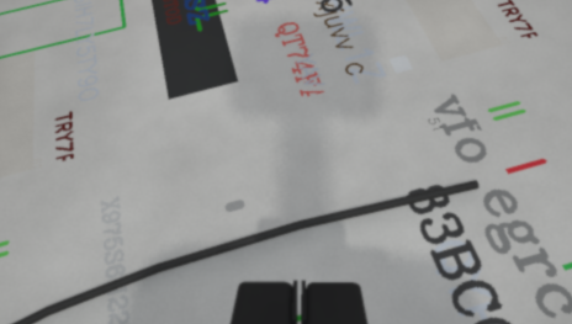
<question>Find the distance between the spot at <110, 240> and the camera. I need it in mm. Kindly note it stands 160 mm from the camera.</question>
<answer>160</answer>
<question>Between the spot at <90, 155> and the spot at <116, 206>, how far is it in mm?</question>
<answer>23</answer>
